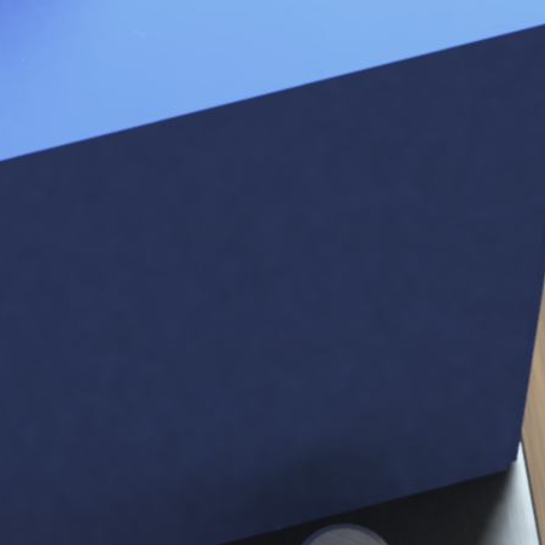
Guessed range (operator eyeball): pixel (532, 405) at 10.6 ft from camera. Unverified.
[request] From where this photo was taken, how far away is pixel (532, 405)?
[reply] The depth at pixel (532, 405) is 10.5 ft.
